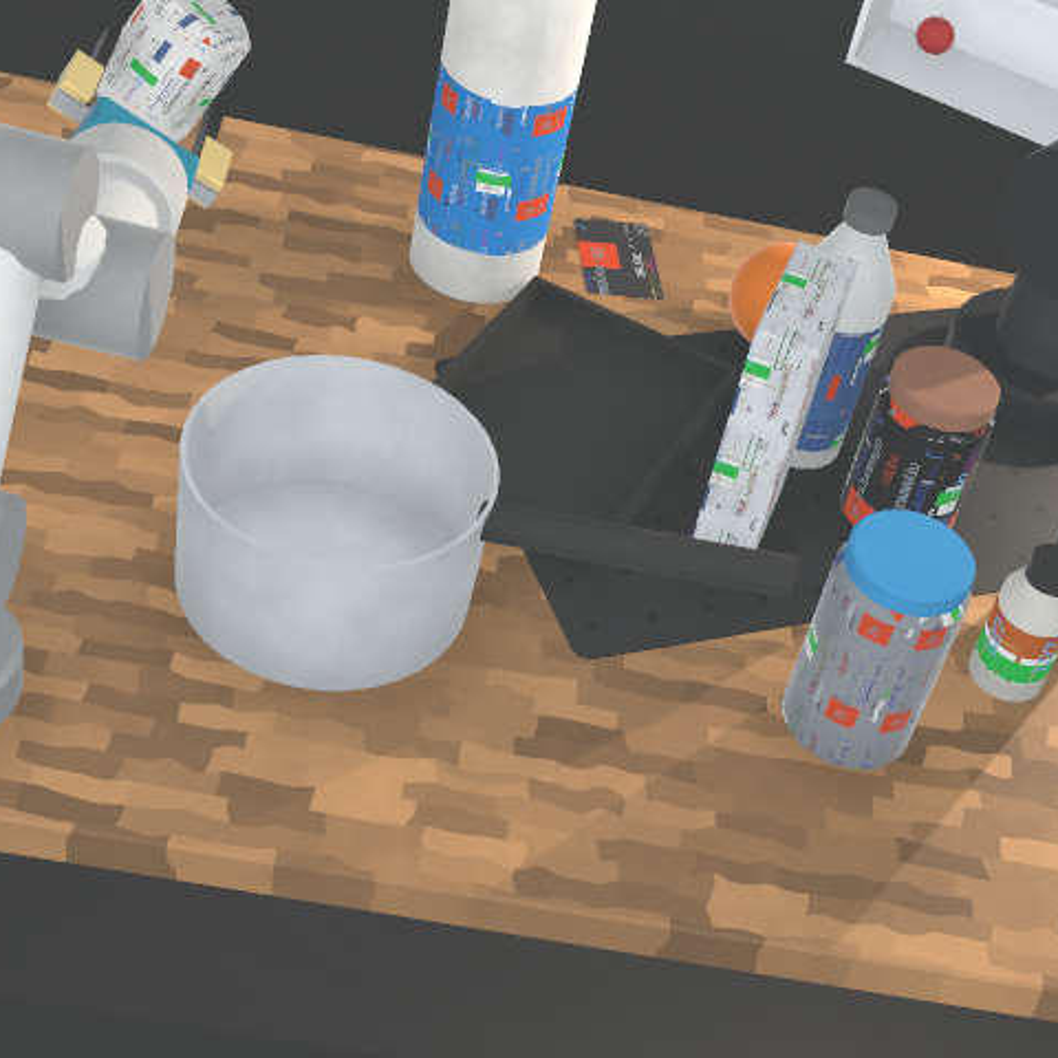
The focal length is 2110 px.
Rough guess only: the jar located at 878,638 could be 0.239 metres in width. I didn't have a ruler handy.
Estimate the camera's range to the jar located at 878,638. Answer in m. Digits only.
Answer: 1.096
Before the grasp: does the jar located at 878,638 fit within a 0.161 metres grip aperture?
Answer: Yes
